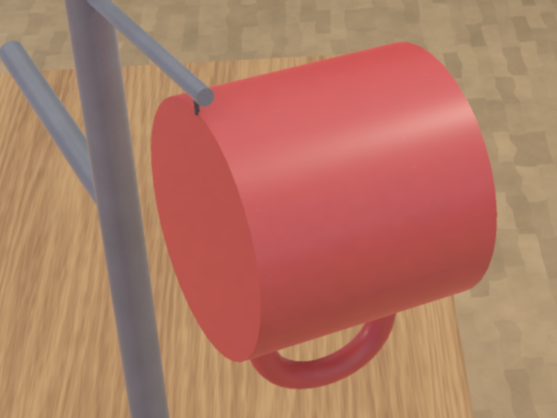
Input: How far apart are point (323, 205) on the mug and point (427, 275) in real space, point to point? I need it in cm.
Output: It comes to 4.7 cm.
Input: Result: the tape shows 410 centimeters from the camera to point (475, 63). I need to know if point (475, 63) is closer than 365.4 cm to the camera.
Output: Nope.
